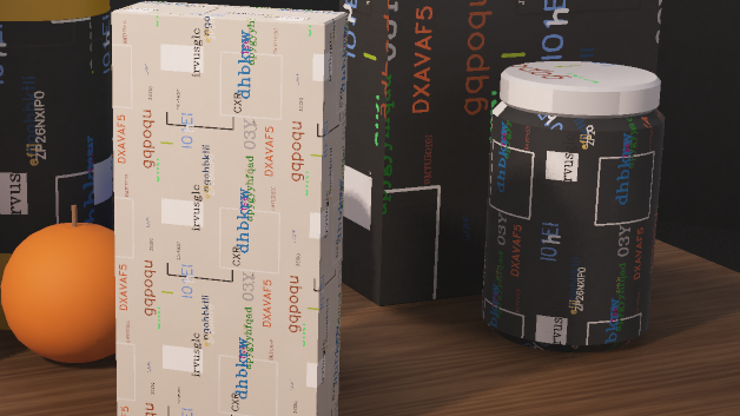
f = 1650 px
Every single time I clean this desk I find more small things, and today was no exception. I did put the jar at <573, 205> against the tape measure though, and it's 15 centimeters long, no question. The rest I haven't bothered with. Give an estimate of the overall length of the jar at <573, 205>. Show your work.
Actual span = 15.0 cm (your figure)
So the length is 15.0 cm.
